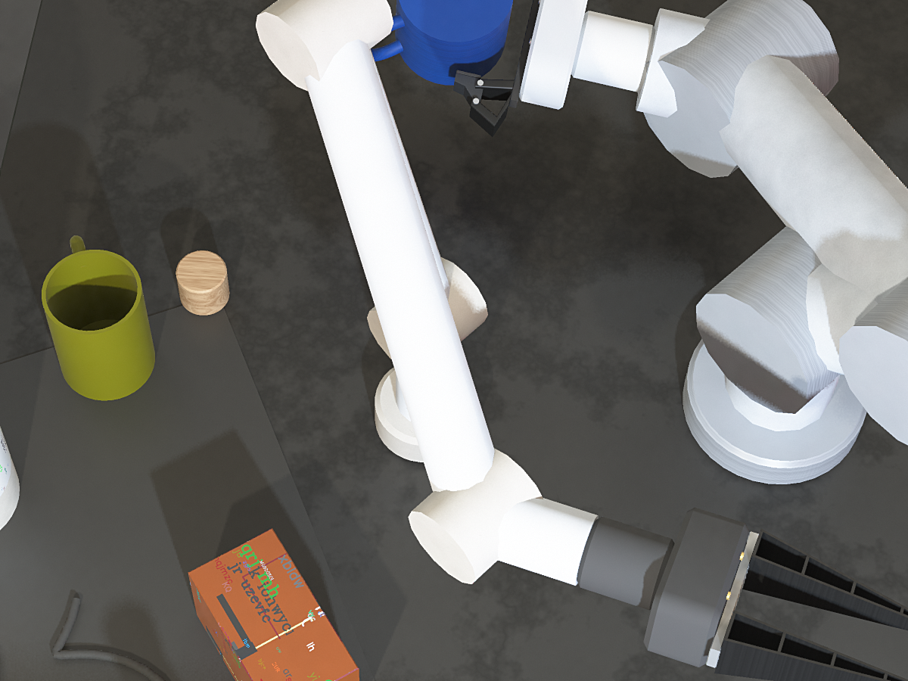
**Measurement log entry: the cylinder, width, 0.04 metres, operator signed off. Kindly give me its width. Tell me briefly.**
The true width of the cylinder is 0.04 metres.

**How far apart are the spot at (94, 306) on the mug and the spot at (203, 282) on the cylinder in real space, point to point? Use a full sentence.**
The straight-line distance between the spot at (94, 306) on the mug and the spot at (203, 282) on the cylinder is 0.09 metres.

